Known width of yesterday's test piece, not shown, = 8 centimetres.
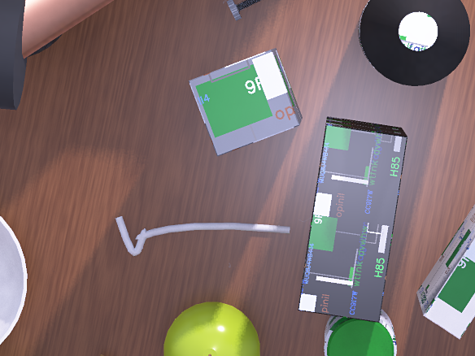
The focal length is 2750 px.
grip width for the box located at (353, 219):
7 centimetres.
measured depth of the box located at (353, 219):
222 centimetres.
